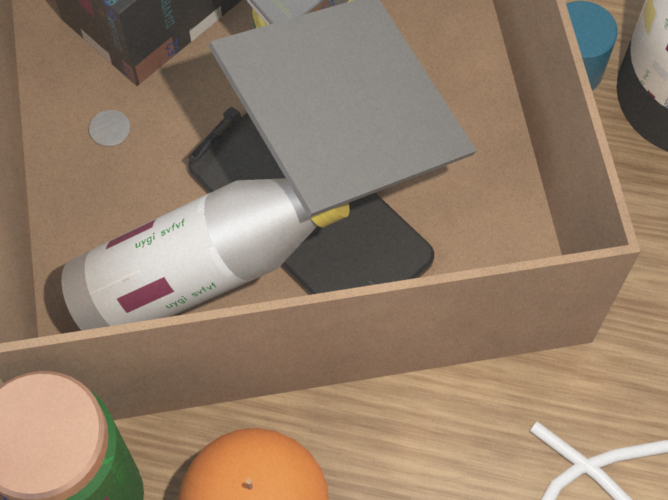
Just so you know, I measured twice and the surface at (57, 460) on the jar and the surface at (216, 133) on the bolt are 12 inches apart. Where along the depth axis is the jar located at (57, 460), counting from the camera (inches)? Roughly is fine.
27
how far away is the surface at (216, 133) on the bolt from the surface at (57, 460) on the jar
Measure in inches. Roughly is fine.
12
